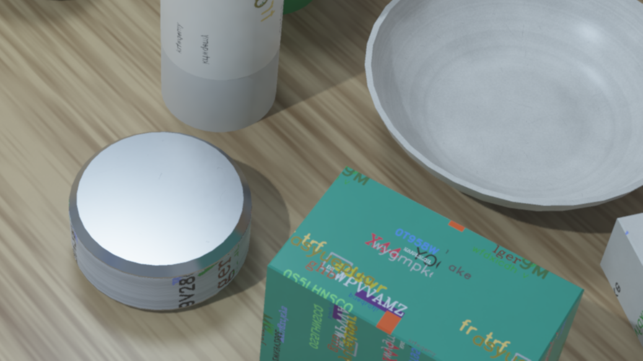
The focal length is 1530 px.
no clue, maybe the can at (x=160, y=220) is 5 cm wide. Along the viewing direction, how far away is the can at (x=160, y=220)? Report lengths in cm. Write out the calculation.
Actual size ≈ 8.3 cm
Edge pixels: (69, 221), (250, 221)
Apparent size = 250 − 69 = 181 px
Distance from the camera = focal length × actual size ÷ apparent size = 1530 × 8.3 ÷ 181 = 70.2 cm
